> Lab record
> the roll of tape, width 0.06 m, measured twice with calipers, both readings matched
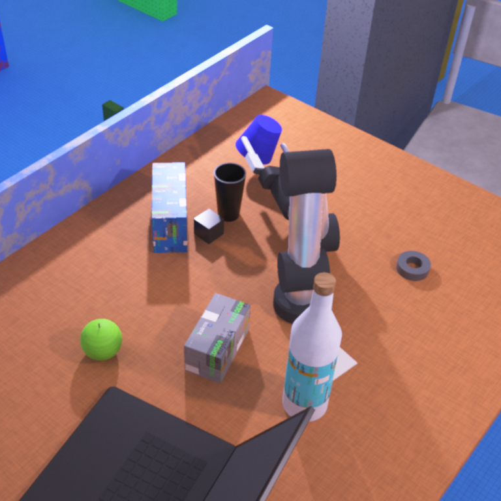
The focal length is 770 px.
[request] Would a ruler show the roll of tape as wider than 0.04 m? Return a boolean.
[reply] true
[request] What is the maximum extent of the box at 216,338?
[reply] 0.14 m
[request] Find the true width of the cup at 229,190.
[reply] 0.05 m
